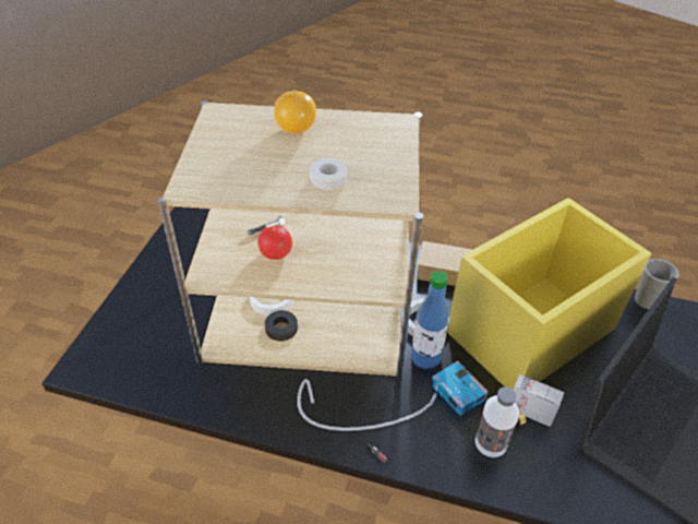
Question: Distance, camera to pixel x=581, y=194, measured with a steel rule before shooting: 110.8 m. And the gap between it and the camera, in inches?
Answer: It looks closer to 110.8 inches, so I'd double-check that 110.8 m.

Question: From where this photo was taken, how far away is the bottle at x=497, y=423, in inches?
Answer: approximately 42.6 inches

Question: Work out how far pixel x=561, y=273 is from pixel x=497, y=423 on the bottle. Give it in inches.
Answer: approximately 18.5 inches

